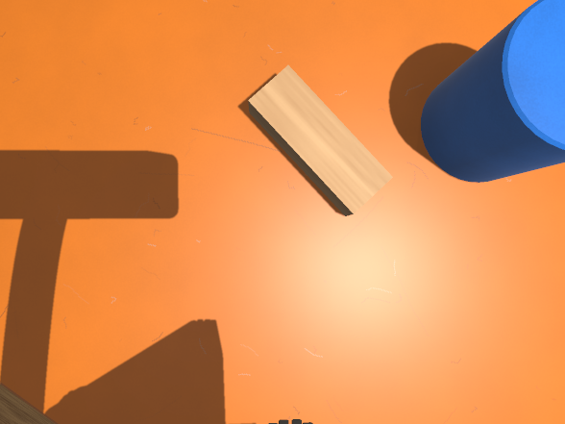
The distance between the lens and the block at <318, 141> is 209 mm.
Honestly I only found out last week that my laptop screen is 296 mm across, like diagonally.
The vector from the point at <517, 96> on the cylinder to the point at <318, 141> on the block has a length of 85 mm.
